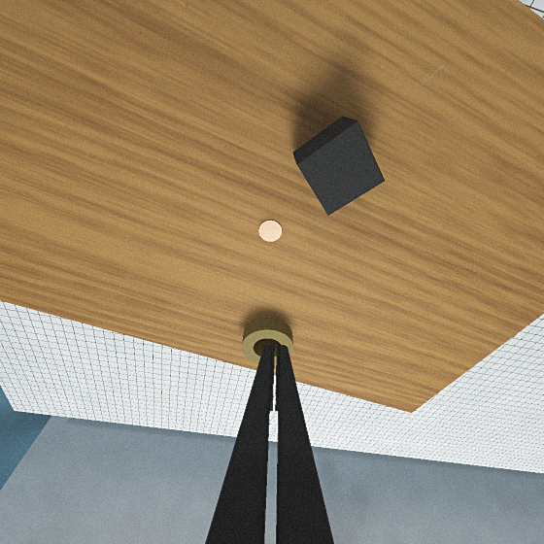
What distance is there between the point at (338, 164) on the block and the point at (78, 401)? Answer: 18.5 inches.
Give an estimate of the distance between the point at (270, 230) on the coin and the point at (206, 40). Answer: 5.3 inches.
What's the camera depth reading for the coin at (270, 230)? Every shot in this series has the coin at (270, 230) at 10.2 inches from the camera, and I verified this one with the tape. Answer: 10.2 inches.
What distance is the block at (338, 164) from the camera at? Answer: 7.3 inches.
